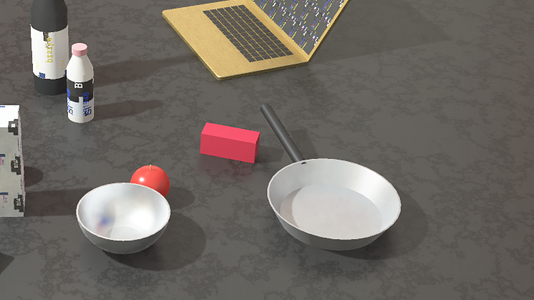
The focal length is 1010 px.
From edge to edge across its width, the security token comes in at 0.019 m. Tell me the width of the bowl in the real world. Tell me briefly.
Approximately 0.16 m.
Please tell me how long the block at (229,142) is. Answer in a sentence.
My estimate is 0.11 m.
